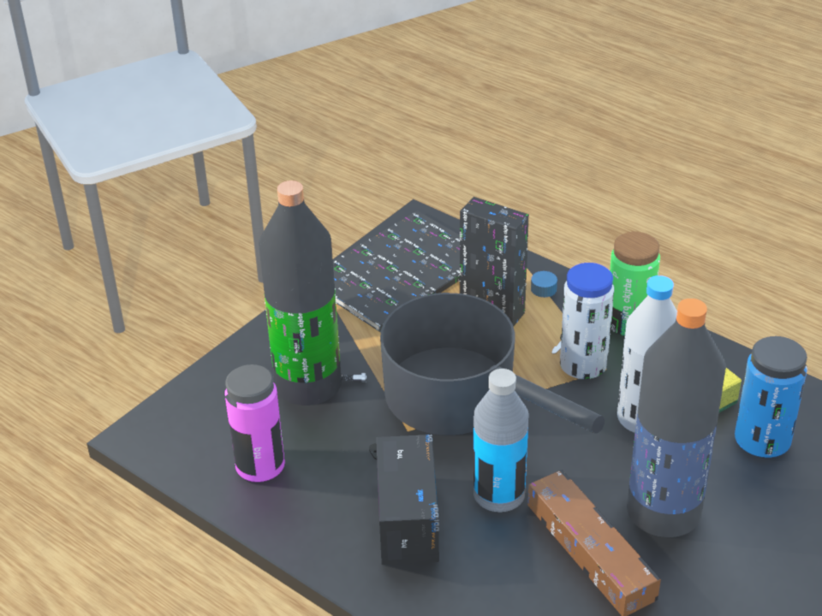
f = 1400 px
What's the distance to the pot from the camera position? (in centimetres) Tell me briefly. I'd estimate 187 cm.
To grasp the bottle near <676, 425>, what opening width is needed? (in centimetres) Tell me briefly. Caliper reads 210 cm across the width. 210 cm can't be right. It looks like about 8 cm.
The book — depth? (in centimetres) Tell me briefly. Depth: 201 cm.
